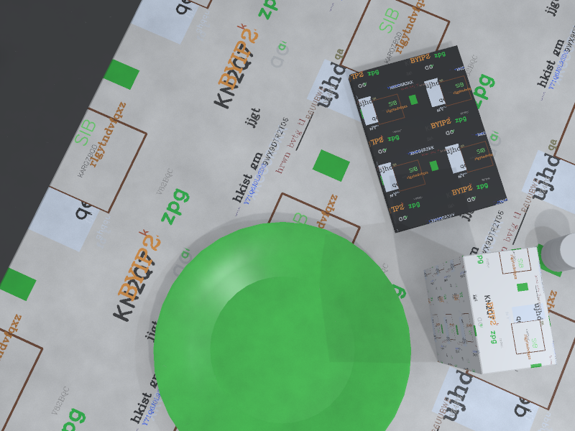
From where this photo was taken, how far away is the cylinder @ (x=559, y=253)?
About 28.1 inches from the camera.
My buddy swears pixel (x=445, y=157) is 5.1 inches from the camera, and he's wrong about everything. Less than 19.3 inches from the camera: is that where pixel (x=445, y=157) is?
No.
